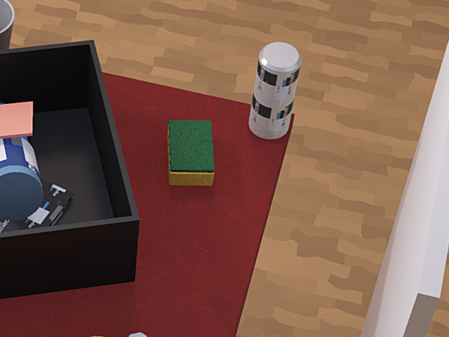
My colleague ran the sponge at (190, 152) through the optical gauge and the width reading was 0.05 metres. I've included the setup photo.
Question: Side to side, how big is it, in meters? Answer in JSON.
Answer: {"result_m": 0.05}

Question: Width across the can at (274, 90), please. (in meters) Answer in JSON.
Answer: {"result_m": 0.04}

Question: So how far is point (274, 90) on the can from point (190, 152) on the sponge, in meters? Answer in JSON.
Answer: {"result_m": 0.11}

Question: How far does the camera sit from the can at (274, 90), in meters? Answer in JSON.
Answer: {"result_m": 1.57}

